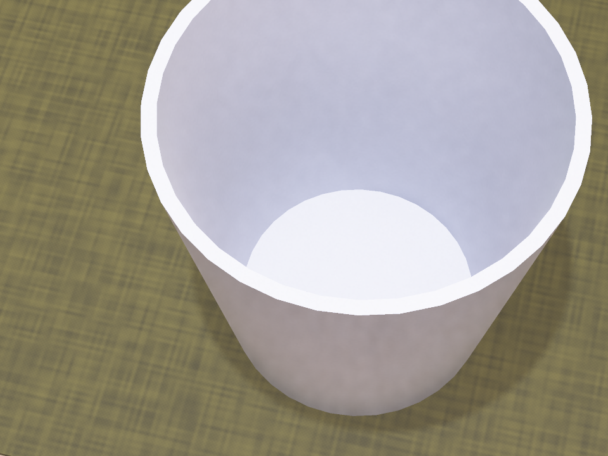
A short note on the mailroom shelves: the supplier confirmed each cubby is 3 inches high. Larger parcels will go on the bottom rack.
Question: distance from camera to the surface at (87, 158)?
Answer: Roughly 15 inches.

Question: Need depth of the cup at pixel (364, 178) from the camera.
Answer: It's roughly 15 inches from the lens.

